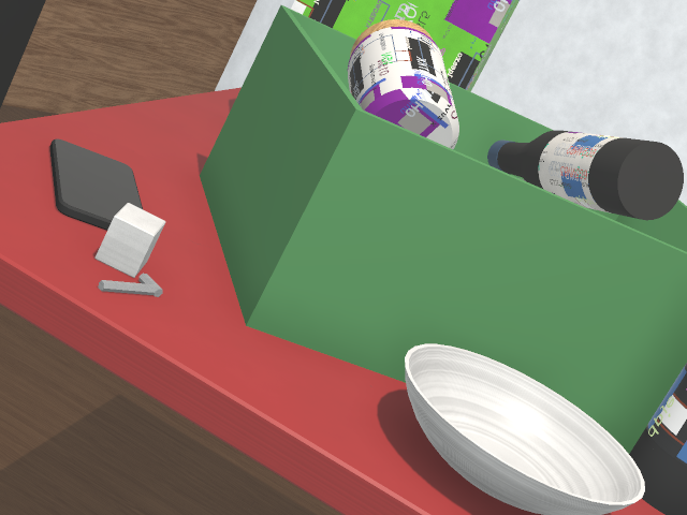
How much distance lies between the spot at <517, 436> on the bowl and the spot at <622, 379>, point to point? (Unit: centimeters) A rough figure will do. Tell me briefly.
Close to 11 centimetres.

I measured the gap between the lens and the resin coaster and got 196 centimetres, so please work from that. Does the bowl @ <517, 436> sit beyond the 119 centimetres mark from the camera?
No.

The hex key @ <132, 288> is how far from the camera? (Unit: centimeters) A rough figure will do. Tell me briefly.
85 centimetres or so.

